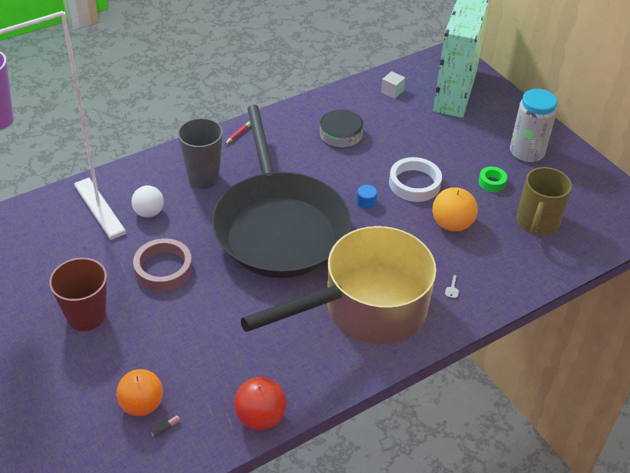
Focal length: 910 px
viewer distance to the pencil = 1.8 m
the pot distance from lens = 1.53 m
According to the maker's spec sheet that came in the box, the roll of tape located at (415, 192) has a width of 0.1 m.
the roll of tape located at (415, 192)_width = 0.1 m
